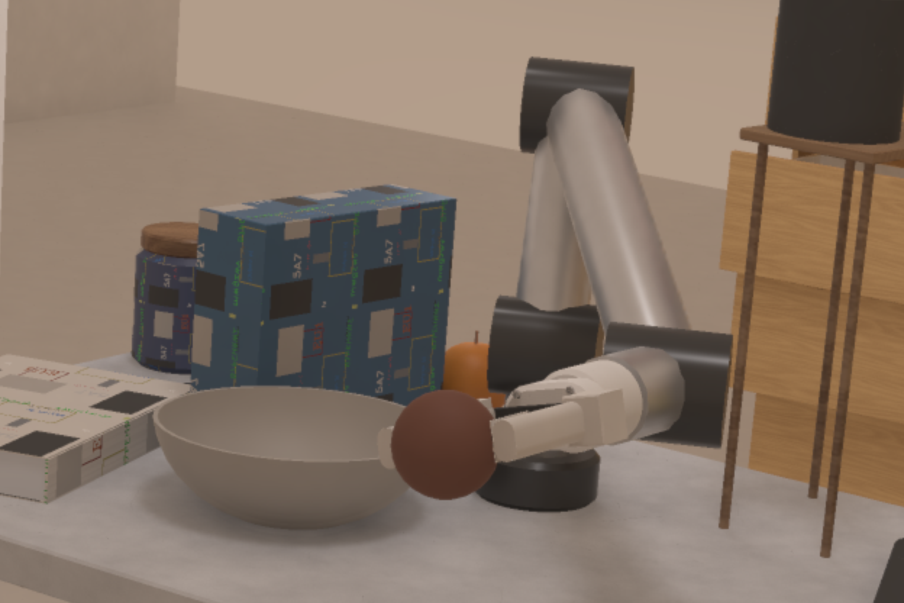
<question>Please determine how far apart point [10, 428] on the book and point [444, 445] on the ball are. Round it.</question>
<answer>58cm.</answer>
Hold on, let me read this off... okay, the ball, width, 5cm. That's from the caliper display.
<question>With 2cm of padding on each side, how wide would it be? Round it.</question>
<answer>9cm.</answer>
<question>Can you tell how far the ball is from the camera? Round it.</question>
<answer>138cm.</answer>
